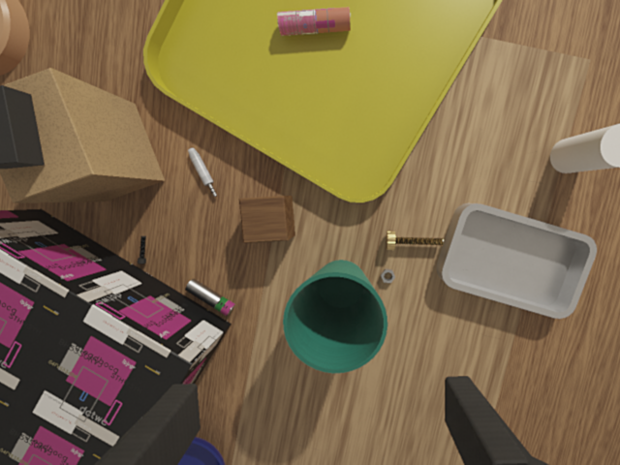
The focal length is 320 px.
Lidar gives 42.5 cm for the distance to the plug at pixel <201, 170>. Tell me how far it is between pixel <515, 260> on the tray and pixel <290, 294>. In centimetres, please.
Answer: 30 cm.
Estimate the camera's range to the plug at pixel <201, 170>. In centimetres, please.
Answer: 42.5 cm.
